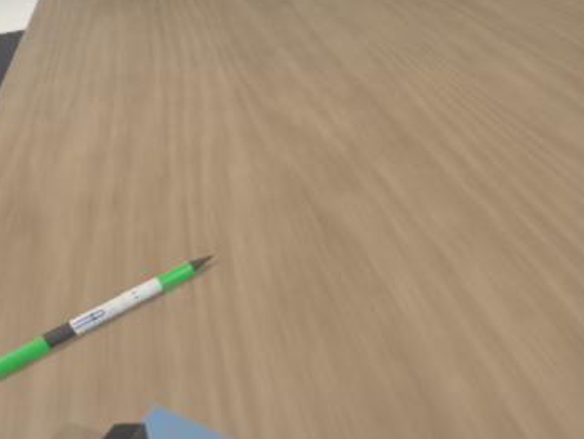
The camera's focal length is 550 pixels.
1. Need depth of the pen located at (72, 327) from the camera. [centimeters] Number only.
30.2
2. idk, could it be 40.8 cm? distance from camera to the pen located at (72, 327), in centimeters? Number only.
30.2
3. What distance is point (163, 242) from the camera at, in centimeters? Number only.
36.5
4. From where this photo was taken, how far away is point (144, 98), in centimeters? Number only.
56.5
